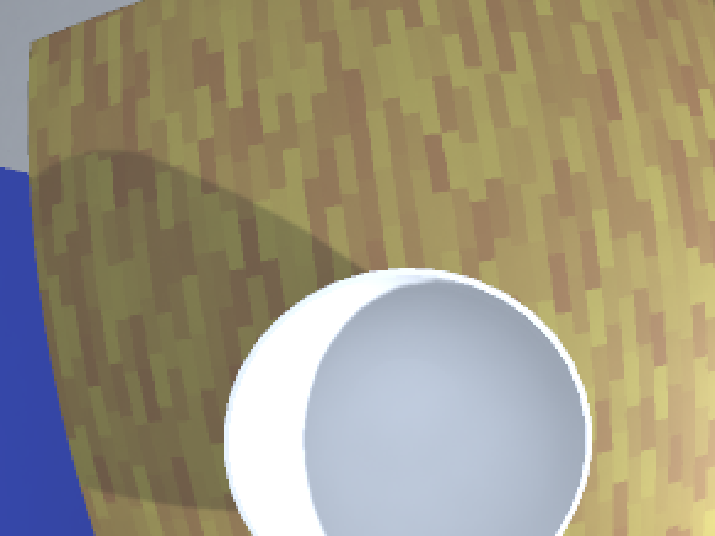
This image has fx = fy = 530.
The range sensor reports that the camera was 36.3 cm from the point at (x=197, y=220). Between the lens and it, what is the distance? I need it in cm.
36.3

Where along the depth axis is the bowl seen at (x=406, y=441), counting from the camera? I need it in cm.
34.7

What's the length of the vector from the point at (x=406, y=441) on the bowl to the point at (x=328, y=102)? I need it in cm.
23.8

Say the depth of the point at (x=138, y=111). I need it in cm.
36.7

